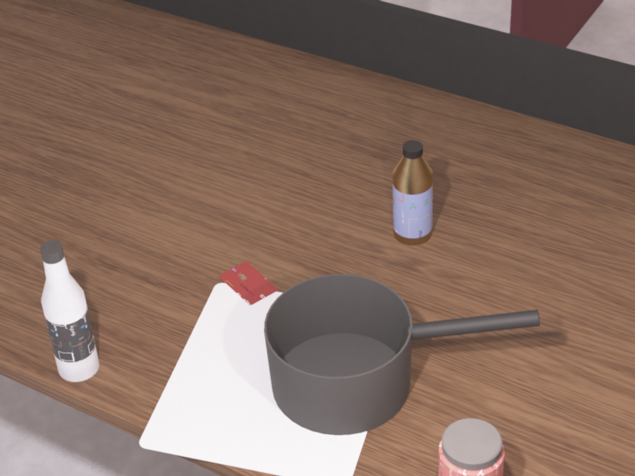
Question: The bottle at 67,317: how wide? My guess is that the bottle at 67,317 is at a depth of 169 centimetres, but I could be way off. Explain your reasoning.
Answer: Distance ≈ 188.2 cm
Edge pixels: (45, 315), (86, 305)
Apparent span = sqrt((86 - 45)^2 + (315 - 305)^2) = 42 px
Focal length ≈ 1360 px
Real span = distance * apparent span / focal length = 188.2 * 42 / 1360 = 5.8 cm
